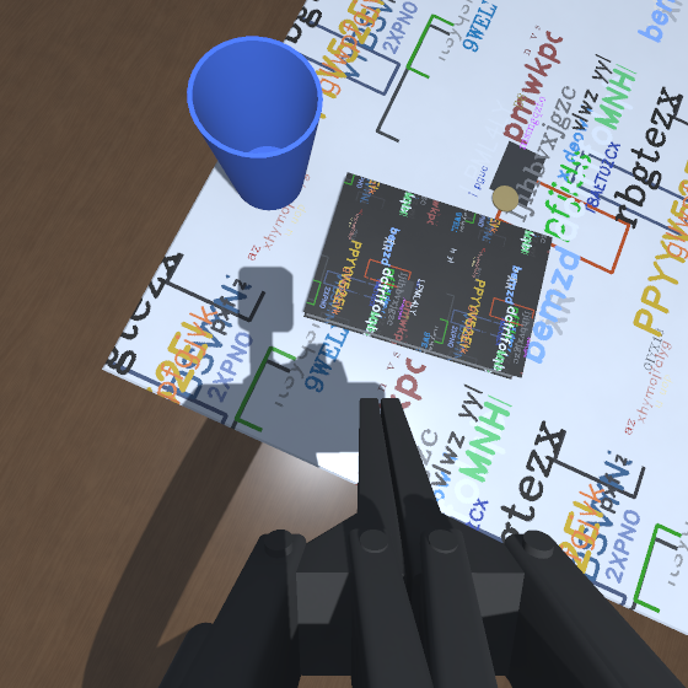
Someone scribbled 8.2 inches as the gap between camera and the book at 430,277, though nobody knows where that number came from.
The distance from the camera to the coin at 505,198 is 14.8 inches.
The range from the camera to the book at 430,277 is 13.5 inches.
